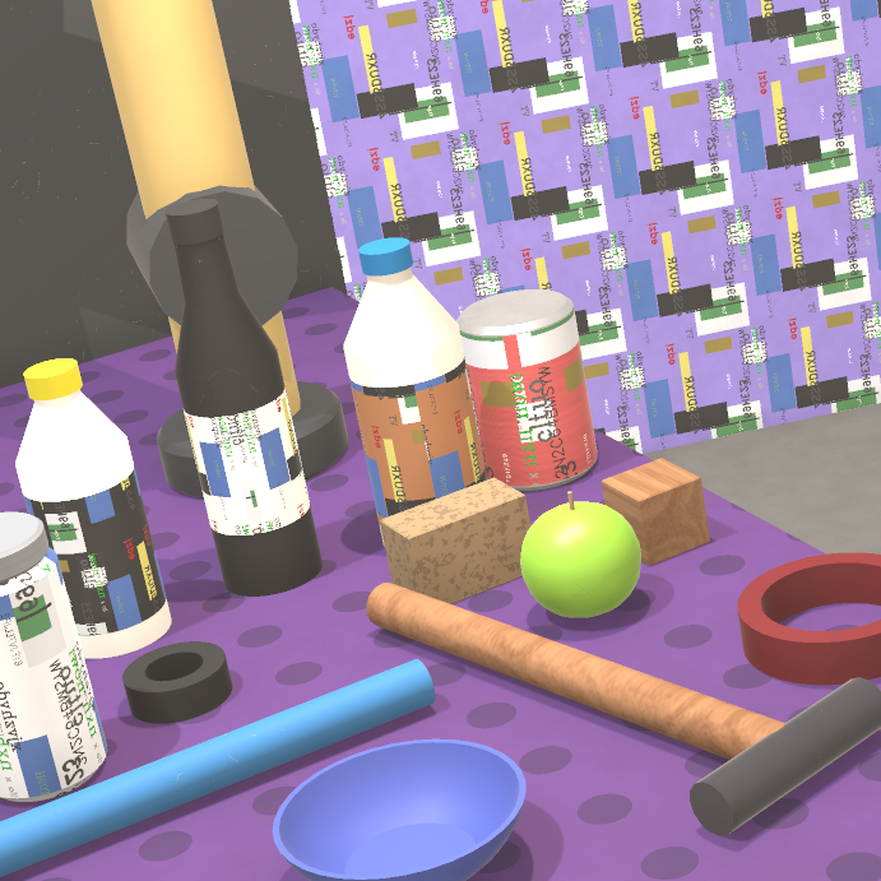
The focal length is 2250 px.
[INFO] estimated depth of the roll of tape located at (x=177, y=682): 119.6 cm.
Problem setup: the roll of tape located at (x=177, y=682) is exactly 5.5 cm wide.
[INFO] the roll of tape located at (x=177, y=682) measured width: 5.5 cm.
